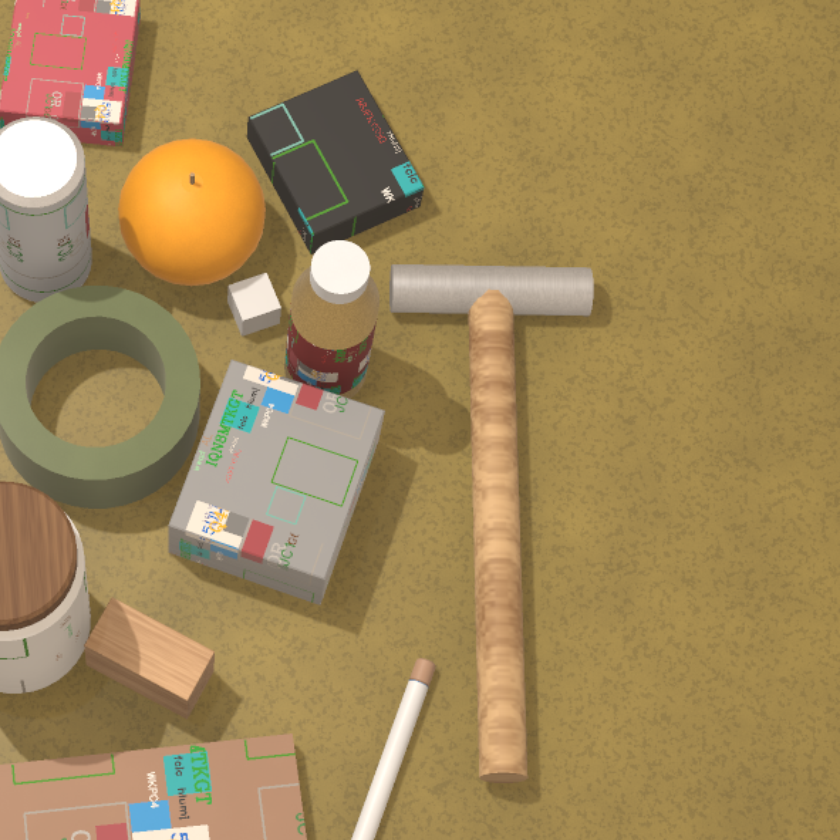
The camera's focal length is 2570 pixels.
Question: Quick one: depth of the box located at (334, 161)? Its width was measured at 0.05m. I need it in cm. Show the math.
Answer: Actual span = 5.0 cm (given)
Endpoints: (278, 192), (391, 130)
Span in the image = √((391 - 278)² + (192 - 130)²) = 129 px
Distance from the camera = focal length × actual span / span in the image = 2570 × 5.0 / 129 = 99.6 cm
